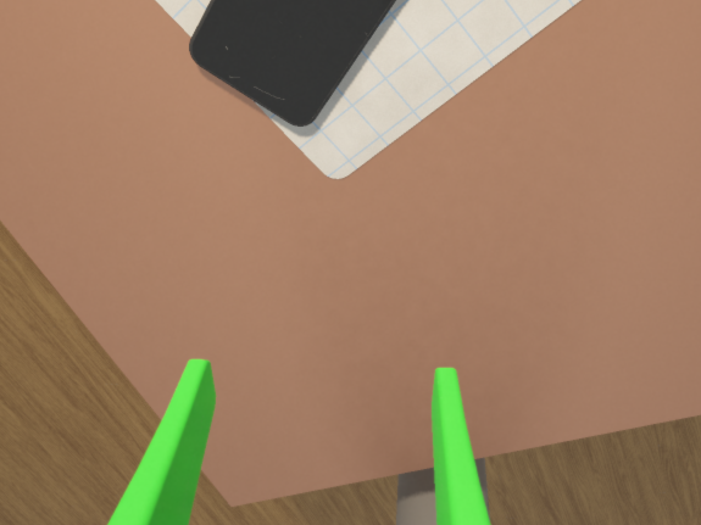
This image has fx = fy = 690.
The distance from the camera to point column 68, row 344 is 138 cm.
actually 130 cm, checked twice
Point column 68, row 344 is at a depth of 130 cm.
